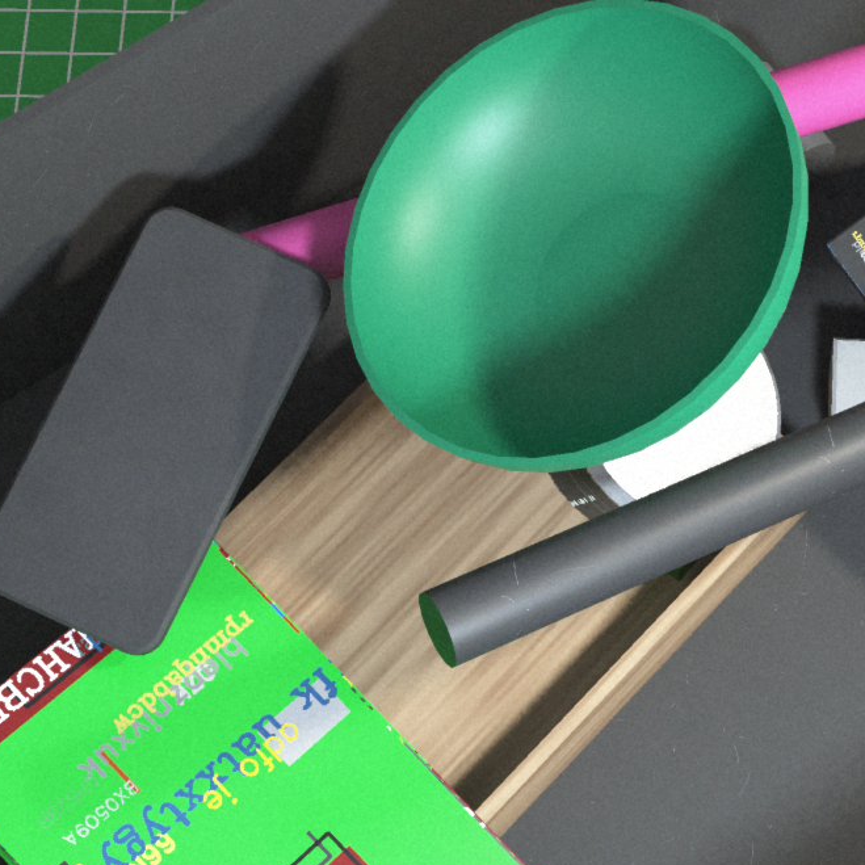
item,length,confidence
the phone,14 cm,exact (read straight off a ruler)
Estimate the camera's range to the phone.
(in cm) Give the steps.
Physical size ≈ 14.0 cm (from the question)
Edges: (57, 622), (248, 239)
Apparent size = sqrt((248 - 57)^2 + (622 - 239)^2) = 428 px
Focal length ≈ 2460 px
Distance = focal length * physical size / apparent size = 2460 * 14.0 / 428 = 80.5 cm
